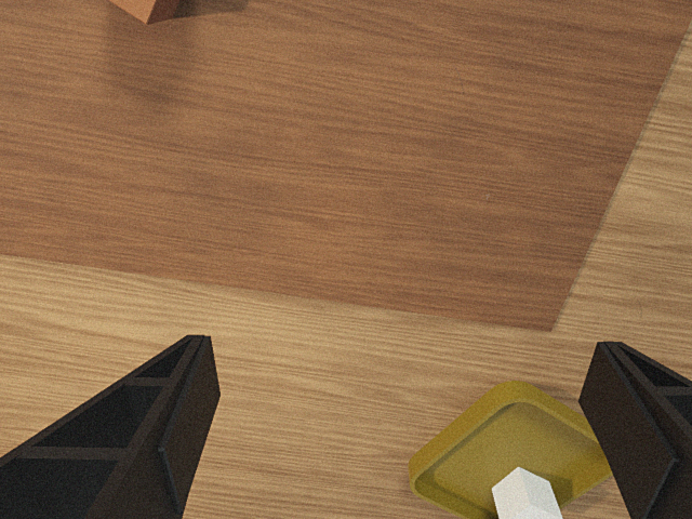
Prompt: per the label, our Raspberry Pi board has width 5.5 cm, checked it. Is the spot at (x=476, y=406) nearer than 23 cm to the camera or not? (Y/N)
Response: N

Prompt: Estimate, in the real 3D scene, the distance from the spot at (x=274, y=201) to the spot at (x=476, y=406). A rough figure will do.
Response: Around 16 cm, point to point.

